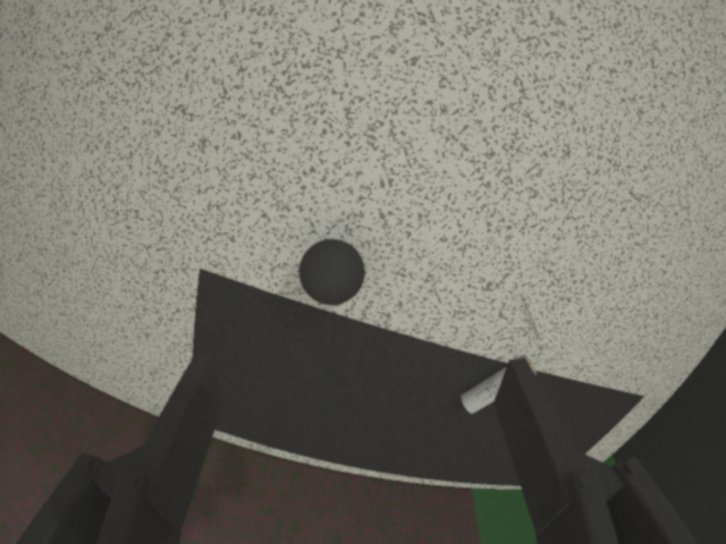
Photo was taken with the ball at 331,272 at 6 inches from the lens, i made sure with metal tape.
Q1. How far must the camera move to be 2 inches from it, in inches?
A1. 4 inches.

